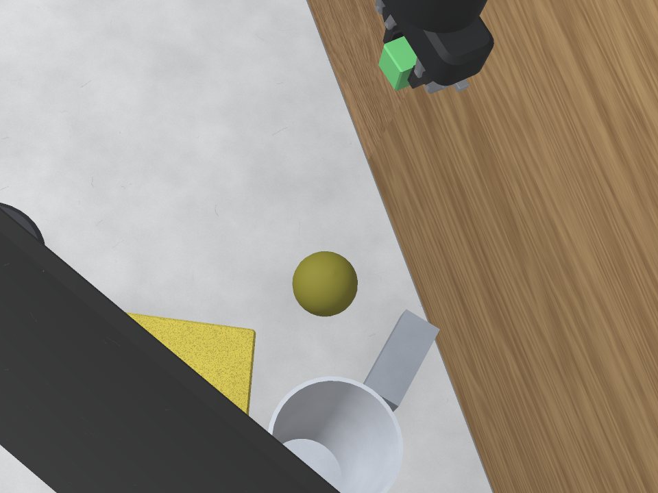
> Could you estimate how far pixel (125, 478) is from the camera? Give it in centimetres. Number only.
61.4
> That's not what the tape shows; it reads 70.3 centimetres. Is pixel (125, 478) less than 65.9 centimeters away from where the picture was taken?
No
